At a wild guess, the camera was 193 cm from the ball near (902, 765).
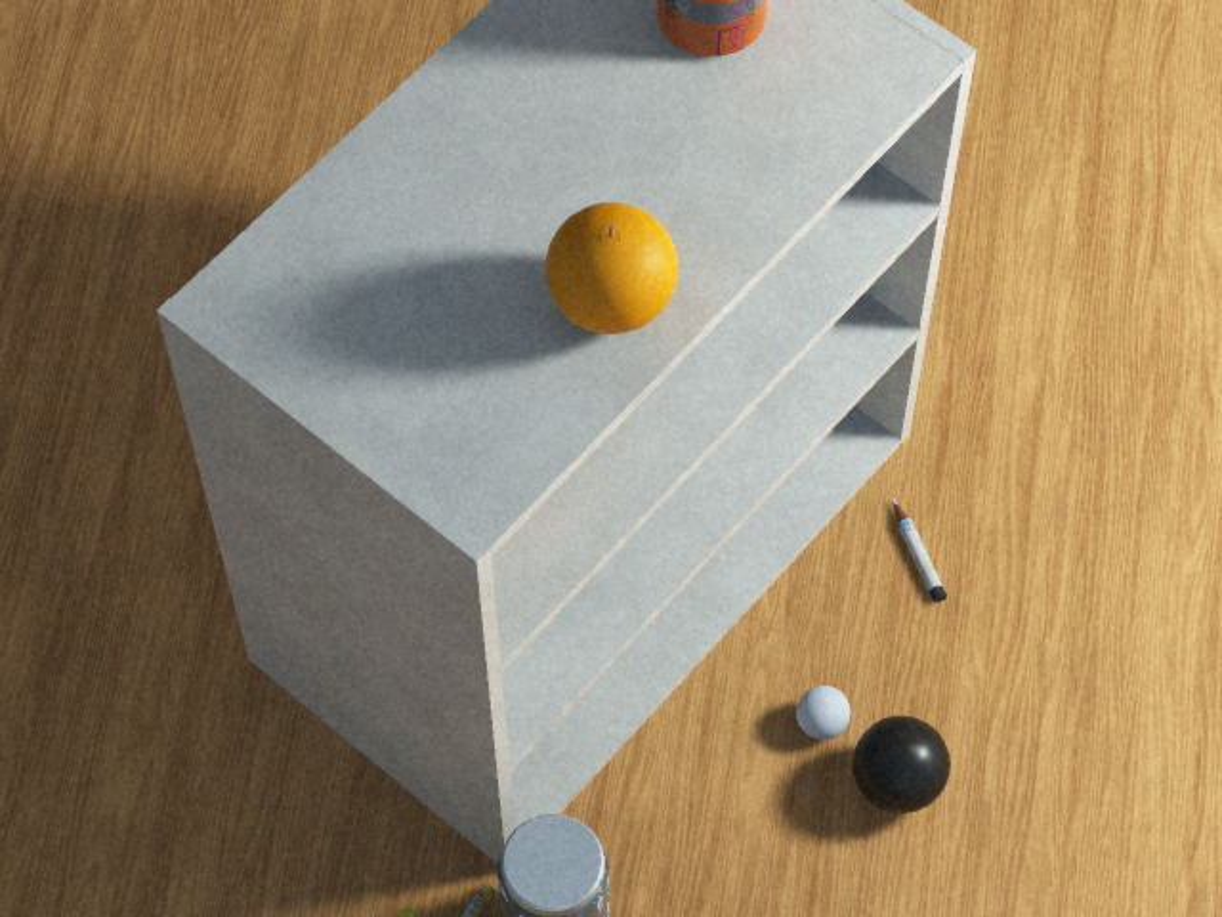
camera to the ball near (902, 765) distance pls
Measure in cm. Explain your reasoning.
Physical size ≈ 6.9 cm
Opposite edges: (858, 786), (943, 743)
Size in pixels = √((943 − 858)² + (786 − 743)²) = 95 px
Focal length ≈ 3060 px
Depth = focal length × physical size / size in pixels = 3060 × 6.9 / 95 = 222.3 cm
